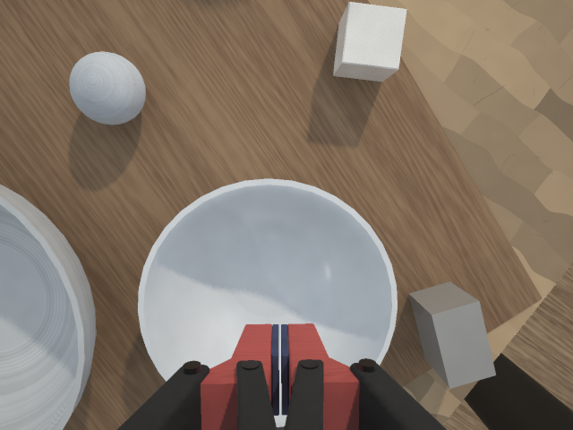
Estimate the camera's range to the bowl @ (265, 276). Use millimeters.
Roughly 253 mm.
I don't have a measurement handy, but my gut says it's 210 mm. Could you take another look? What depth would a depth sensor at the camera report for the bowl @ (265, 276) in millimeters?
Roughly 253 mm.
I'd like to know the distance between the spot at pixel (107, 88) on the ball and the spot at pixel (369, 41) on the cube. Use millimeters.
Roughly 143 mm.
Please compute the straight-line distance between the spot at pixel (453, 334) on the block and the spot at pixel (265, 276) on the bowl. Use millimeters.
Roughly 121 mm.
